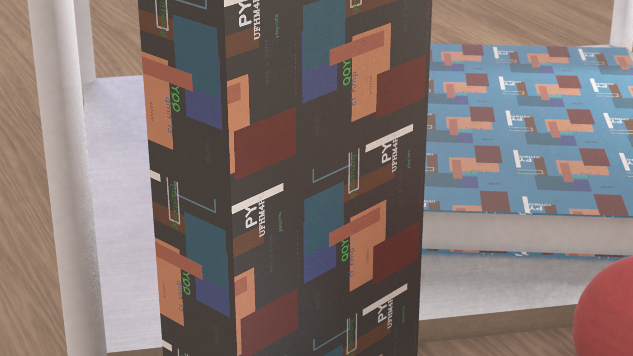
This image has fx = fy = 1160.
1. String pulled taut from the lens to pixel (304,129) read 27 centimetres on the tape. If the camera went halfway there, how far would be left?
13.5 centimetres
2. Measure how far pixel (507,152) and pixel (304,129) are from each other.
18.9 centimetres
